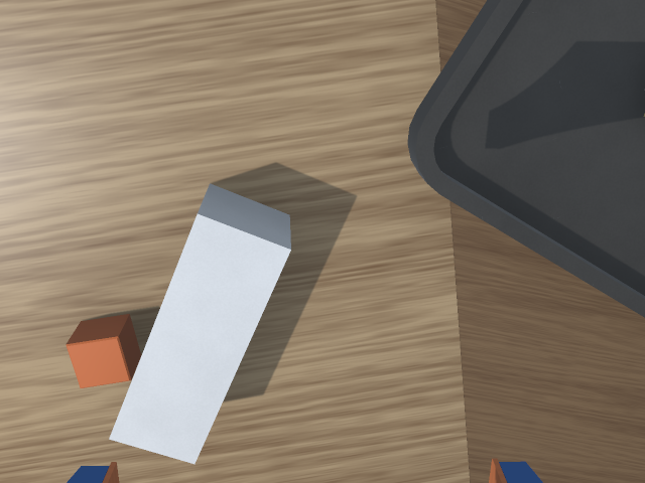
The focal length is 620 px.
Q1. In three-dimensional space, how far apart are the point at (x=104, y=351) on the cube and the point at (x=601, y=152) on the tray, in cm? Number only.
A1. 21.3

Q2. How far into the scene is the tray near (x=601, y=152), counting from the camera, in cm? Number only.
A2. 24.9

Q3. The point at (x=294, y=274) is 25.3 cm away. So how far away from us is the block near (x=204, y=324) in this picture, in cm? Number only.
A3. 21.7

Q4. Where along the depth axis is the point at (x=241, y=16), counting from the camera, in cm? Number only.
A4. 21.8

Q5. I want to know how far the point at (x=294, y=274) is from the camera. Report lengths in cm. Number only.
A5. 25.3

